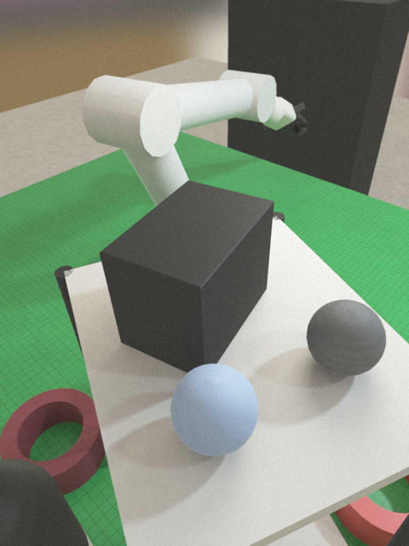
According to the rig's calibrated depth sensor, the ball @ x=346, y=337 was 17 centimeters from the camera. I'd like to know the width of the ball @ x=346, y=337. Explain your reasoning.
Distance: about 17.0 cm (from the question)
Edges: (306, 337), (385, 337)
Apparent size = 385 - 306 = 79 px
Focal length: about 420 px
Actual size = distance * apparent size / focal length = 17.0 * 79 / 420 = 3.2 cm
